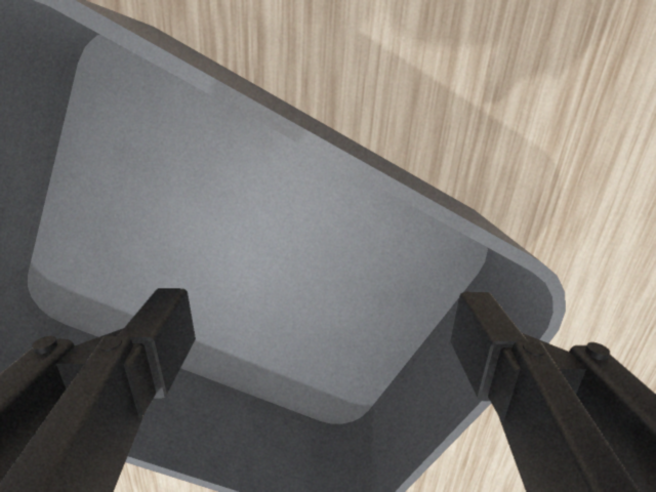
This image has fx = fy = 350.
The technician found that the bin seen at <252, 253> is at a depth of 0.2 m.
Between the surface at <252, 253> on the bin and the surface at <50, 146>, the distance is 0.11 m.
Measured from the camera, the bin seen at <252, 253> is 0.2 m away.
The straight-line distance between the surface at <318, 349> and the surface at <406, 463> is 0.08 m.
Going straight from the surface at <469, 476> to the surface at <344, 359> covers 0.16 m.
